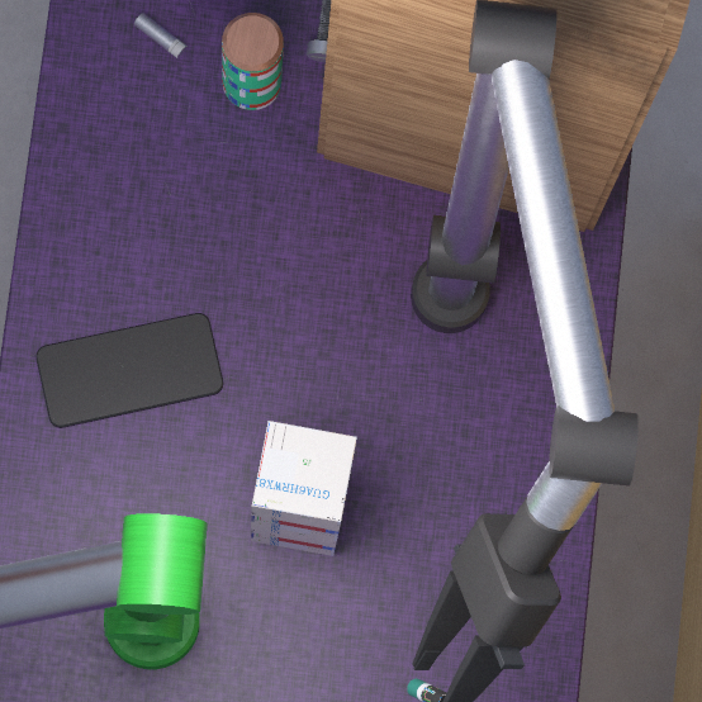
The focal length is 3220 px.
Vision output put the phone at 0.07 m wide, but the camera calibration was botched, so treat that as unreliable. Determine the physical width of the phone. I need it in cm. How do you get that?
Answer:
Depth ≈ 284.7 cm
Edges: (120, 330), (138, 410)
Apparent size = √((138 - 120)² + (410 - 330)²) = 82 px
Actual size = depth × apparent size / focal length = 284.7 × 82 / 3220 = 7.3 cm
